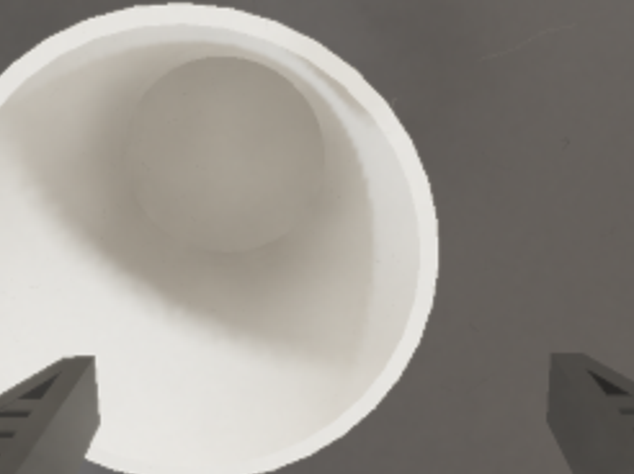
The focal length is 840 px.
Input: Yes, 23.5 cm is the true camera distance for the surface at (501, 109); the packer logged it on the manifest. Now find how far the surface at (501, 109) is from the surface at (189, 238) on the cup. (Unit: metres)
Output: 0.095
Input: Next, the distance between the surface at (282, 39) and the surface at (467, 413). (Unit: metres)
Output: 0.162
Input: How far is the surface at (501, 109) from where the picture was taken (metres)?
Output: 0.235
